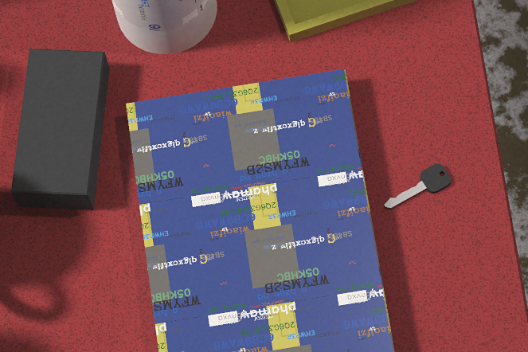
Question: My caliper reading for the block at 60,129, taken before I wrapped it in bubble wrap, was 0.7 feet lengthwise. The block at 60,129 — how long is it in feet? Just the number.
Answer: 0.7

